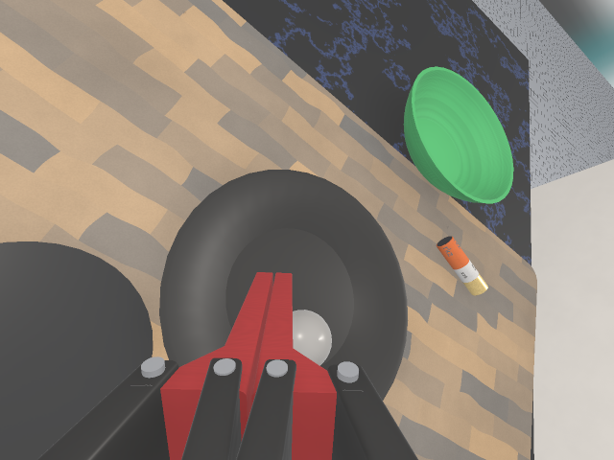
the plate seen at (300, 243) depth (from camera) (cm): 19.5
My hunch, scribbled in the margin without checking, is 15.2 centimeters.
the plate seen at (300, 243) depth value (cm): 19.5
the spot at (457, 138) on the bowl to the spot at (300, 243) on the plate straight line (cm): 20.8
